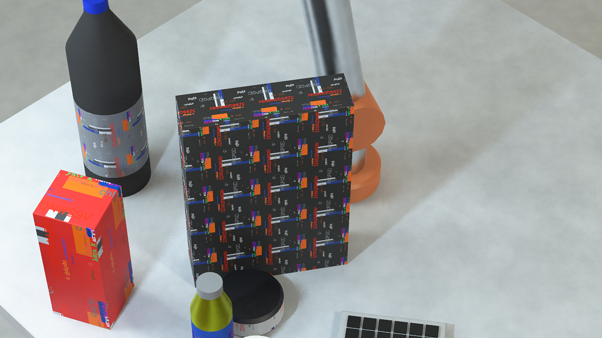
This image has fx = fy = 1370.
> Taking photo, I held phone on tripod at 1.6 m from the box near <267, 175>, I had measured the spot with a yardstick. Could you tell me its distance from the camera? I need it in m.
1.6 m, going by the figure you gave.
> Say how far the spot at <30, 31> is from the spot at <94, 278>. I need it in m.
It comes to 1.8 m.
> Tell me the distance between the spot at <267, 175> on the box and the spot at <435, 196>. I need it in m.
0.3 m
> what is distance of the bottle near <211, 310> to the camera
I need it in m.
The camera is 1.5 m from the bottle near <211, 310>.
